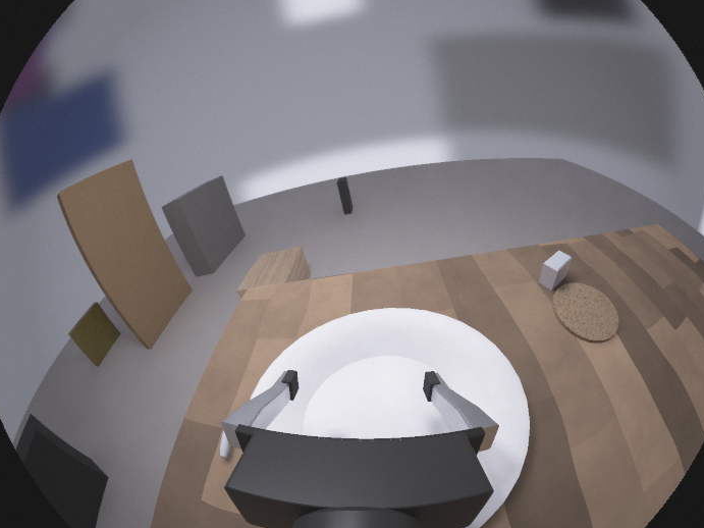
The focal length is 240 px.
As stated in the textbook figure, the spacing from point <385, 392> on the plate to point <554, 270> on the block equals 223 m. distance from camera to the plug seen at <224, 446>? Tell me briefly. That's 141 mm.
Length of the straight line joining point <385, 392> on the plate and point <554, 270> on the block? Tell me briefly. That 223 m doesn't fit this picture. I'd estimate 223 mm.
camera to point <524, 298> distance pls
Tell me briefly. Close to 221 mm.
